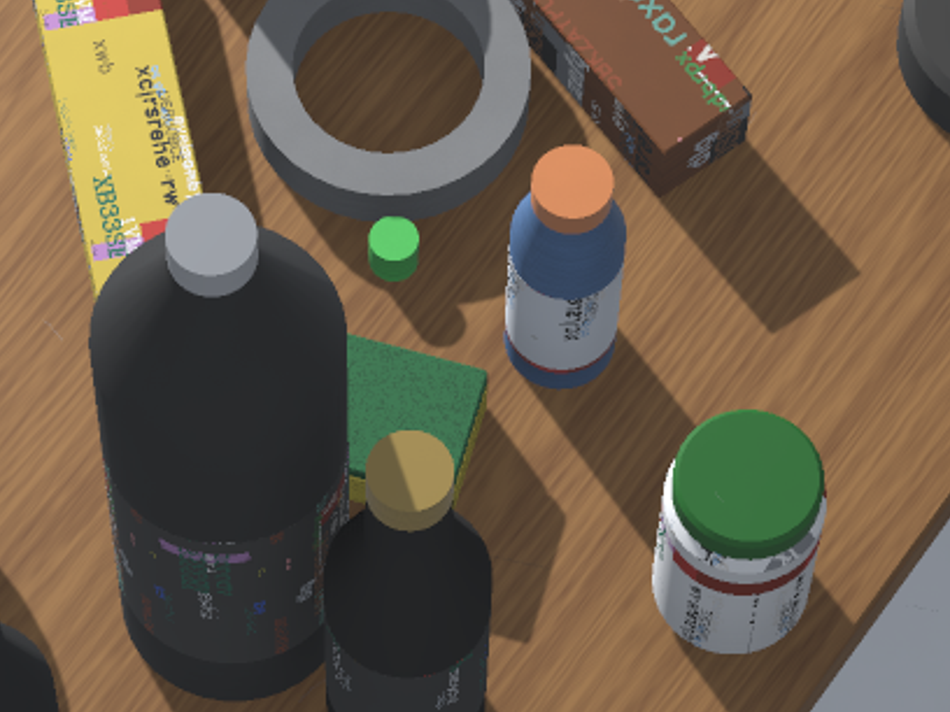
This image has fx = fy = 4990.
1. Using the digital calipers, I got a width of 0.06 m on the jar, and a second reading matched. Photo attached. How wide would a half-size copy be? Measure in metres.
It works out to 0.03 m.
